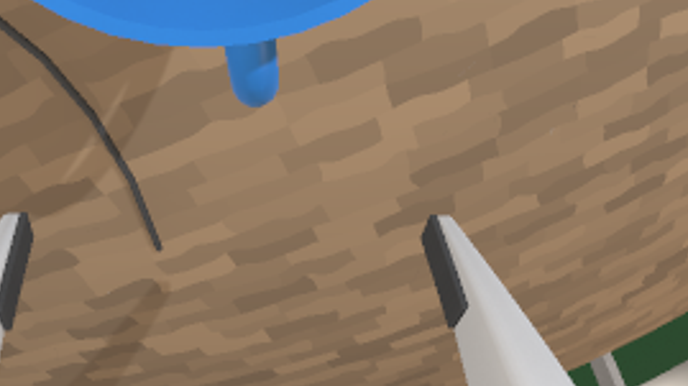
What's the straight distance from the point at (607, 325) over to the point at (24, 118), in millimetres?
469 millimeters

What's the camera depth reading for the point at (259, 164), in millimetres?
Close to 240 millimeters.

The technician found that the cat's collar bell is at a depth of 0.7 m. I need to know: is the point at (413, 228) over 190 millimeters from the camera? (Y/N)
Y.

